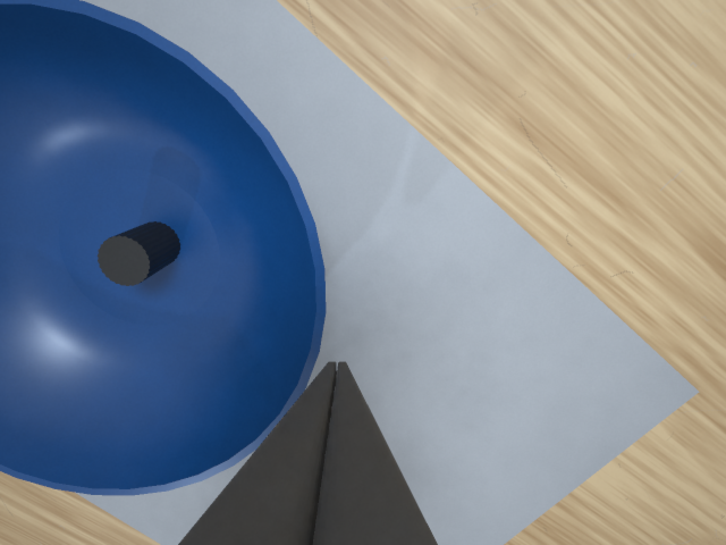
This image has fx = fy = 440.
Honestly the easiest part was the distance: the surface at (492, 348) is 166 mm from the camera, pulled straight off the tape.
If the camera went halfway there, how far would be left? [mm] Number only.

83

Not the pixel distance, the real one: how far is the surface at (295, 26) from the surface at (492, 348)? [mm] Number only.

130

